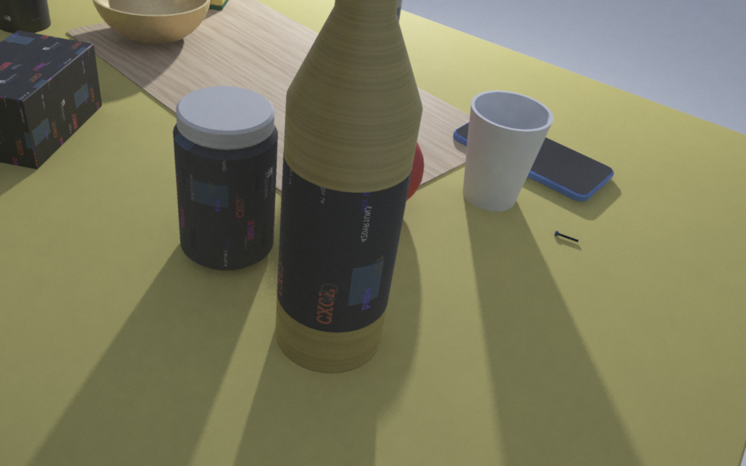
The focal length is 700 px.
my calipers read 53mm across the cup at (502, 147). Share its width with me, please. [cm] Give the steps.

True size = 5.3 cm (your figure)
No estimate is needed, so the answer is 5.3 cm.
